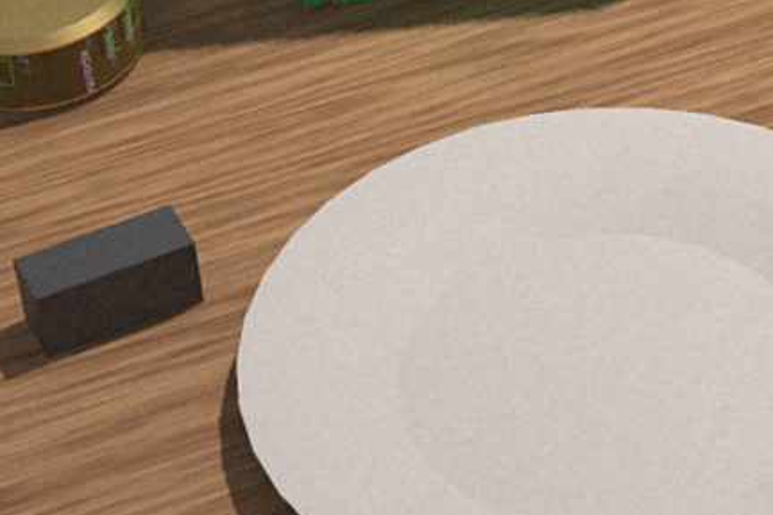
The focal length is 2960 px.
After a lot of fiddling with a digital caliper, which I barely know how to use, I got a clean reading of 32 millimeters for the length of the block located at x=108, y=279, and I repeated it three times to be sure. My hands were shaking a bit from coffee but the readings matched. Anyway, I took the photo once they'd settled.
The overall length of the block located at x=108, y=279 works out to 32 millimeters.
